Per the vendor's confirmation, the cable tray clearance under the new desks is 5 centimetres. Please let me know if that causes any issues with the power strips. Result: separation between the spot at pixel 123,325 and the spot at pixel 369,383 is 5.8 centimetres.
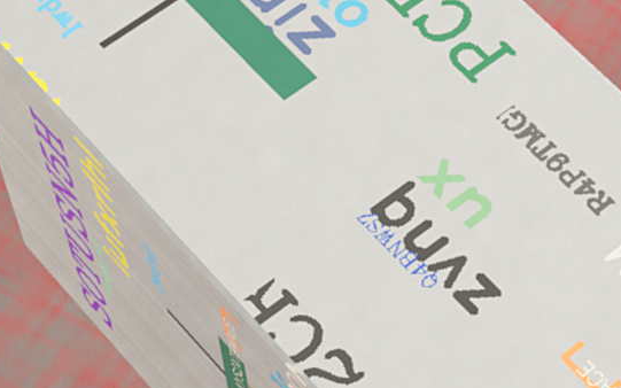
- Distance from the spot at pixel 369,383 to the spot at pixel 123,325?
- Based on your figure, 5.8 centimetres.
